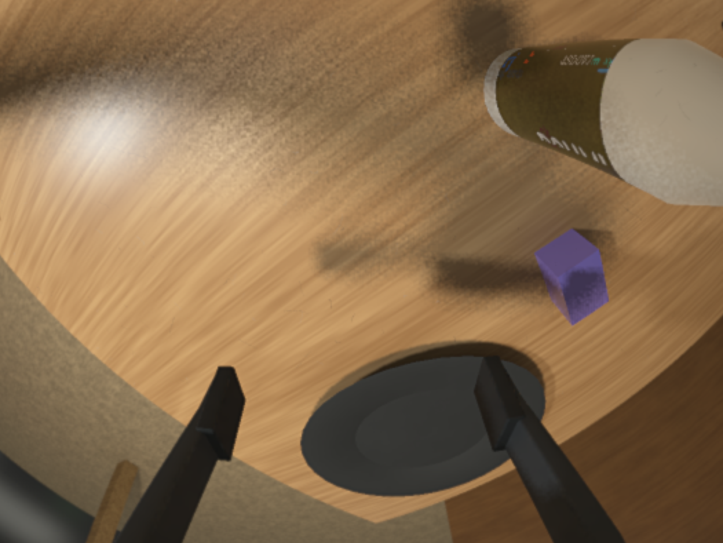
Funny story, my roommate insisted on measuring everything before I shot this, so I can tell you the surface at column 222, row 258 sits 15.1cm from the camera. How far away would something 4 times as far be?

60.4cm

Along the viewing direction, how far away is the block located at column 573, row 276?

13.8cm

